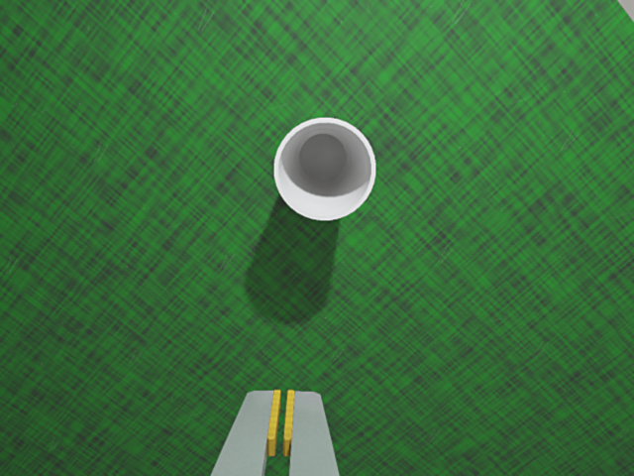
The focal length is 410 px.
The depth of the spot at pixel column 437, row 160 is 16.5 inches.
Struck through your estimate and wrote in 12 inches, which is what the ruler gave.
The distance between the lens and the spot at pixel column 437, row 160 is 12 inches.
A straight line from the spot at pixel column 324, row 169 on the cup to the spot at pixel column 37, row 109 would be 8.3 inches long.
